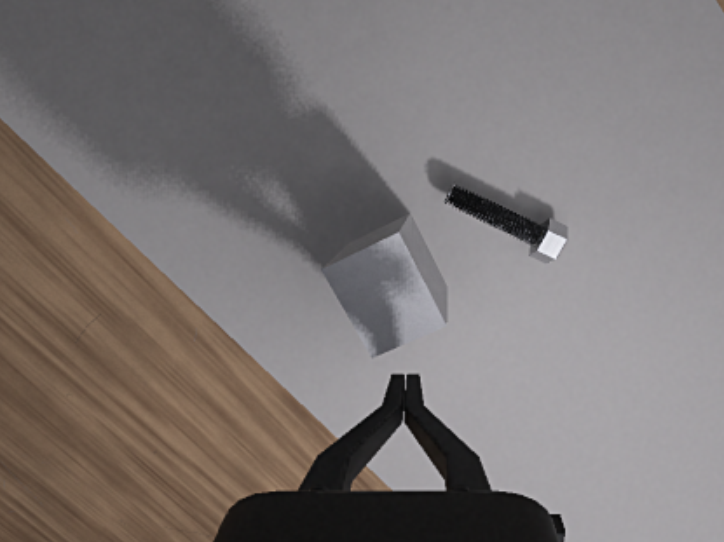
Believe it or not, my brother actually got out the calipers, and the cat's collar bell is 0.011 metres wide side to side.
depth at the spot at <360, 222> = 0.2 metres
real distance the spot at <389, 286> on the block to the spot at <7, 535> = 0.302 metres
